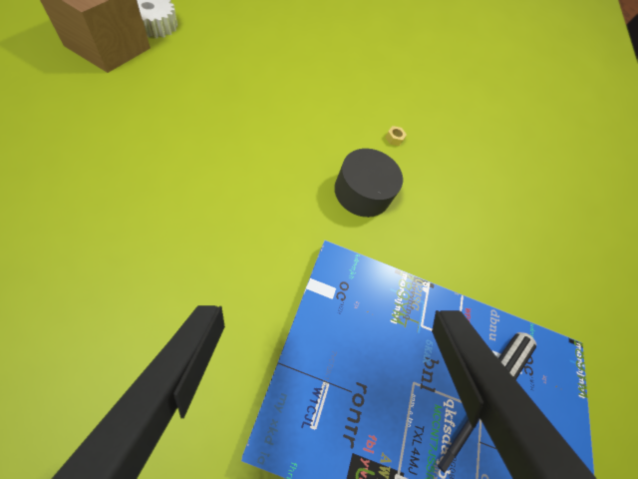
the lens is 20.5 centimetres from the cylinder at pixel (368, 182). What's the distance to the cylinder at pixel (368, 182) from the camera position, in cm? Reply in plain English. Measured from the camera, the cylinder at pixel (368, 182) is 20.5 centimetres away.
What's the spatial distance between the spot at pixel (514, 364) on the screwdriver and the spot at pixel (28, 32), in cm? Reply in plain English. The straight-line distance between the spot at pixel (514, 364) on the screwdriver and the spot at pixel (28, 32) is 39.2 centimetres.
